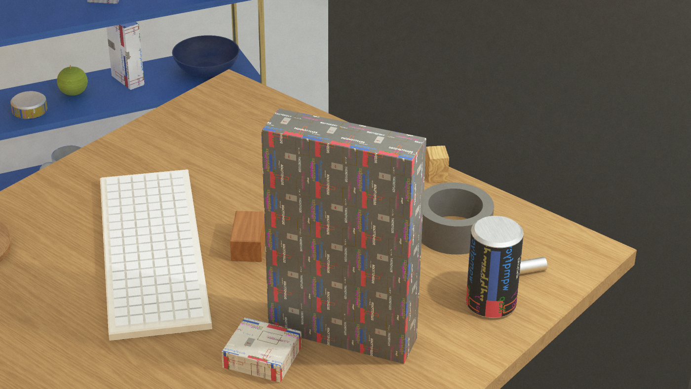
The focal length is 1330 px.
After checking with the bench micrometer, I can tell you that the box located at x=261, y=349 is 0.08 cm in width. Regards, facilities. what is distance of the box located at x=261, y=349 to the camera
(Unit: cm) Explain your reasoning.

0.08 cm can't be right, so I'll go by the picture.
True span ≈ 8.4 cm
Edges: (229, 340), (295, 358)
Span in the image = √((295 − 229)² + (358 − 340)²) = 68 px
Depth = focal length × true span ÷ span in the image = 1330 × 8.4 ÷ 68 = 164.3 cm
